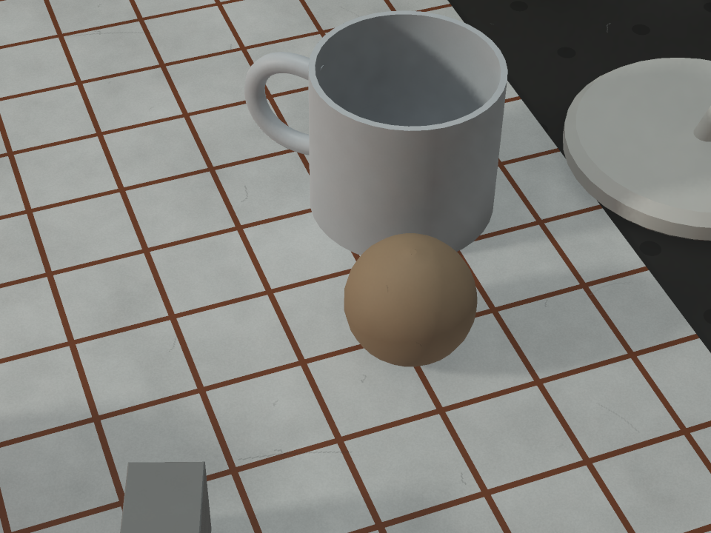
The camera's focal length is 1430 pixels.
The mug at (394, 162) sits 623 mm from the camera.
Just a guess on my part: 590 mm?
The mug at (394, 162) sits 623 mm from the camera.
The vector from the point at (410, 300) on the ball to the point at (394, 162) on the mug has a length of 73 mm.
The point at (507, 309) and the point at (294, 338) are 97 mm apart.
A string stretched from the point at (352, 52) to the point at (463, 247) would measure 106 mm.
